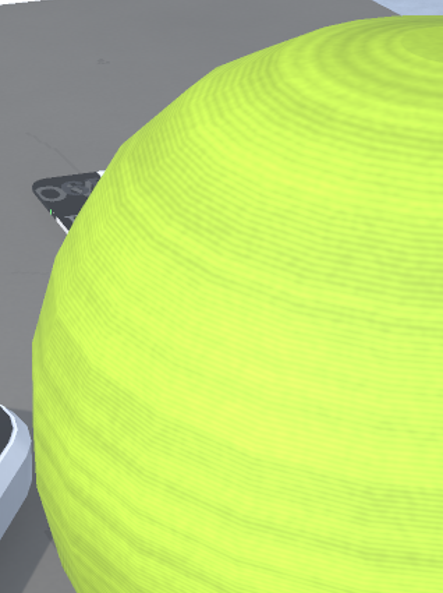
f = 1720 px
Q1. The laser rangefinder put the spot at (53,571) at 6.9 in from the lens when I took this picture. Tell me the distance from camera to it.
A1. 6.9 in

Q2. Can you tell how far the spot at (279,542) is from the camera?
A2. Approx. 4.6 in

